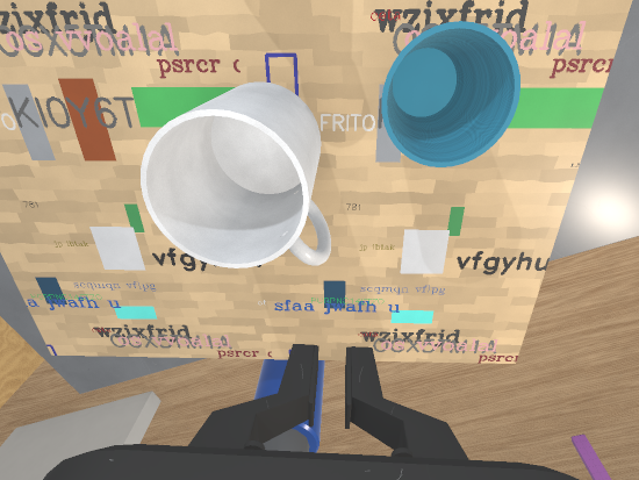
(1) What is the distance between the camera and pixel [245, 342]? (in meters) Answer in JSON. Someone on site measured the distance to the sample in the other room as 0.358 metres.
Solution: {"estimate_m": 0.406}
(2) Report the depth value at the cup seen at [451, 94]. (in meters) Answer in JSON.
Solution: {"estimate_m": 0.278}
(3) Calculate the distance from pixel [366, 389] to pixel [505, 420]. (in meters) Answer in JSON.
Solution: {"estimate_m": 1.755}
